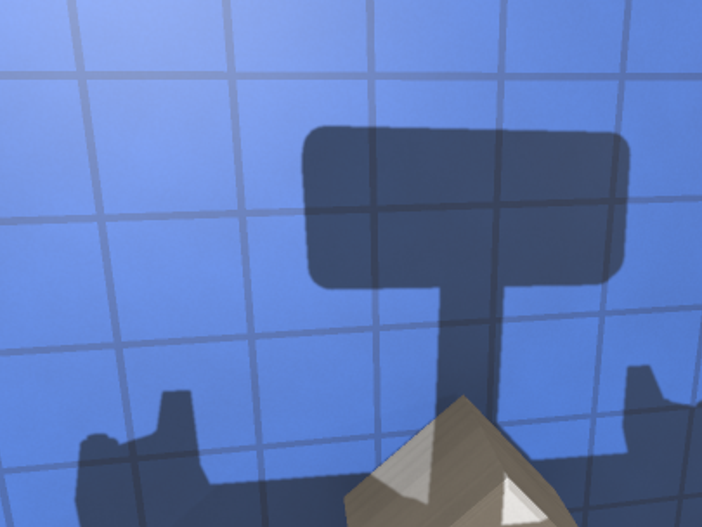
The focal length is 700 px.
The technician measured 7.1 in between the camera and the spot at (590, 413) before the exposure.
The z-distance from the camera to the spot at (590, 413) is 7.1 in.
